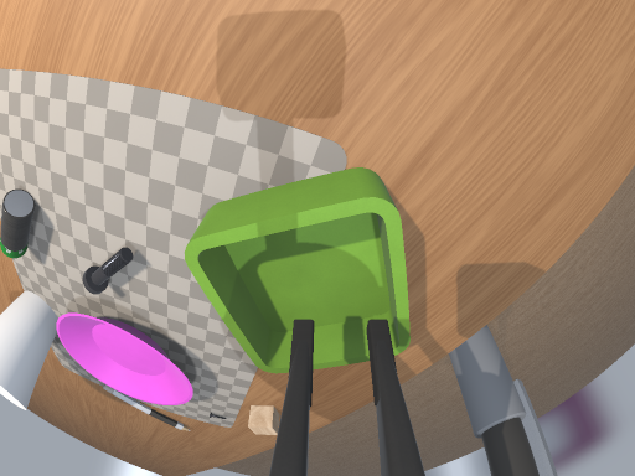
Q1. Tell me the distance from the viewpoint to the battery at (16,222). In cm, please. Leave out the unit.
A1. 11.9

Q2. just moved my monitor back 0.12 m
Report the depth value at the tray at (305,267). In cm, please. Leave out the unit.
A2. 16.2

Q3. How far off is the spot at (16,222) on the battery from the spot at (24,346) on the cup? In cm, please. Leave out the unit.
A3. 12.4

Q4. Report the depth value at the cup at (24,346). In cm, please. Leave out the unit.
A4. 15.1

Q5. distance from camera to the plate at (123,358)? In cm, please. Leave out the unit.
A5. 22.6

